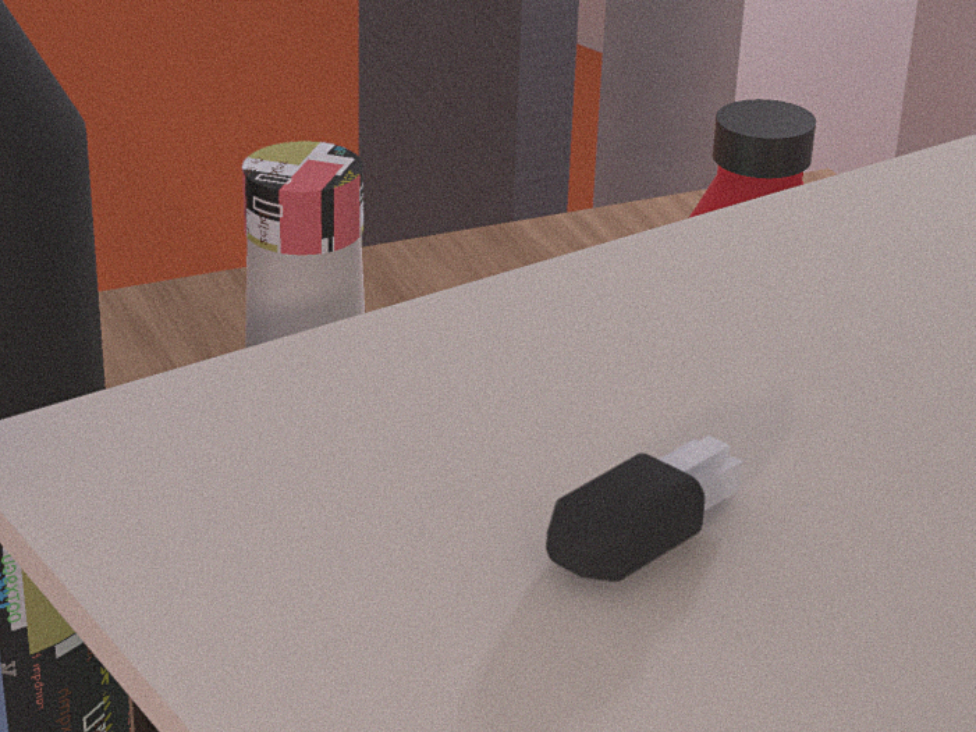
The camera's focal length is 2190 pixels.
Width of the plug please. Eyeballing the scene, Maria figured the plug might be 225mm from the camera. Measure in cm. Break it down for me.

Depth ≈ 41.0 cm
Endpoints: (620, 465), (669, 550)
Size in pixels = sqrt((669 - 620)^2 + (550 - 465)^2) = 98 px
Physical size = depth * size in pixels / focal length = 41.0 * 98 / 2190 = 1.8 cm
